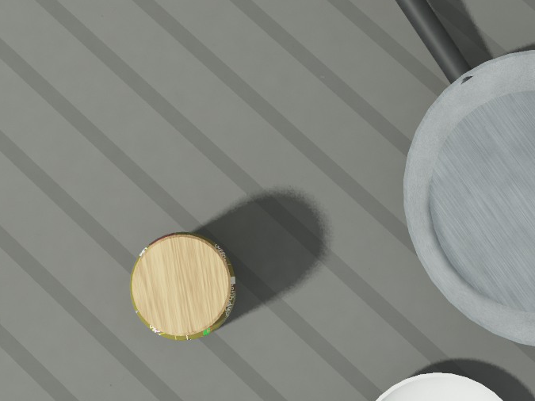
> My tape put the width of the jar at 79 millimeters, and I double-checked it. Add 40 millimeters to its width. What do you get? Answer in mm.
119
